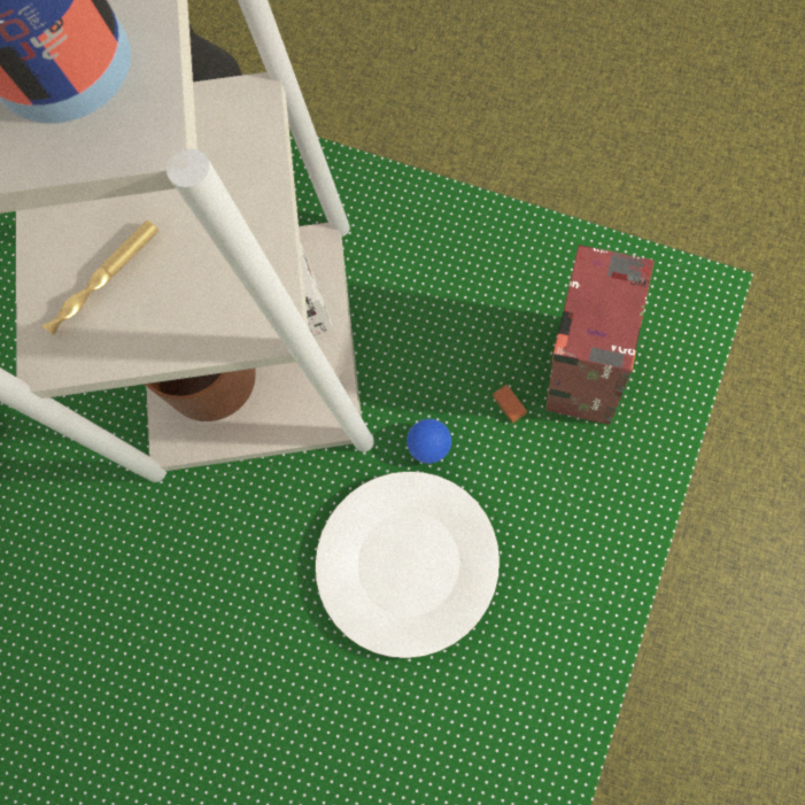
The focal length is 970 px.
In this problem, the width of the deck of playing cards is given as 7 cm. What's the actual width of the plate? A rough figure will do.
17 cm
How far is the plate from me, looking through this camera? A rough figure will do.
92 cm
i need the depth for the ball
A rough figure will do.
92 cm
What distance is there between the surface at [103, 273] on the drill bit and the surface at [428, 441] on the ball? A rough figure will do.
34 cm
